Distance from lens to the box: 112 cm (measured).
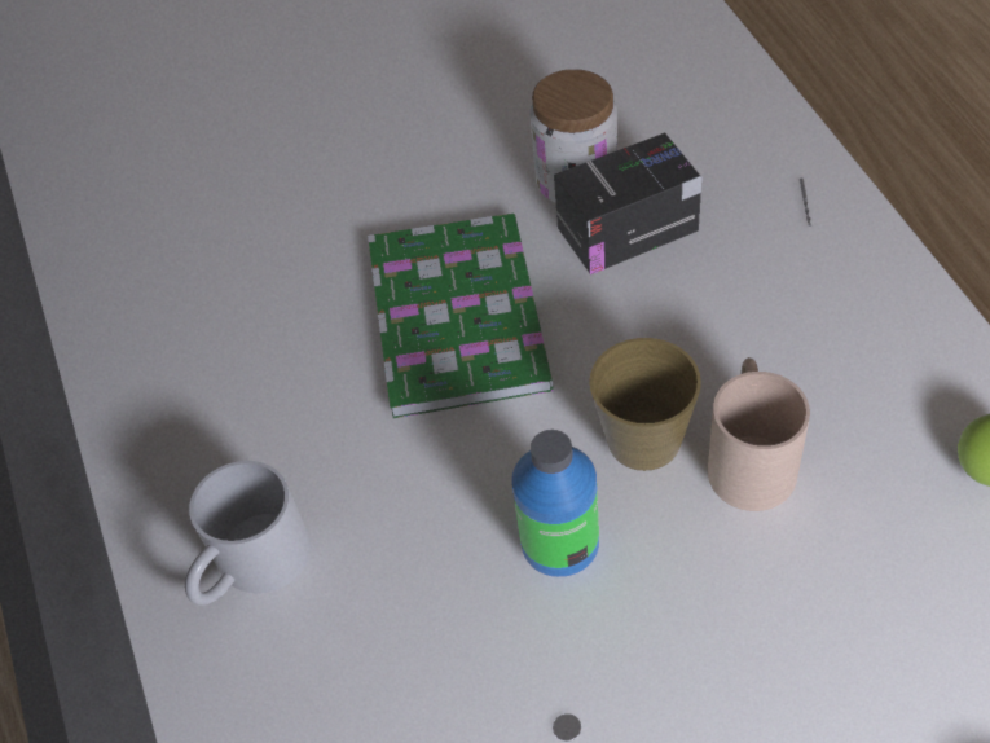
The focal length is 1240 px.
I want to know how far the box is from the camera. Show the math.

Depth = 112.0 cm (as stated)
There's nothing to calculate: the depth is 112.0 cm.
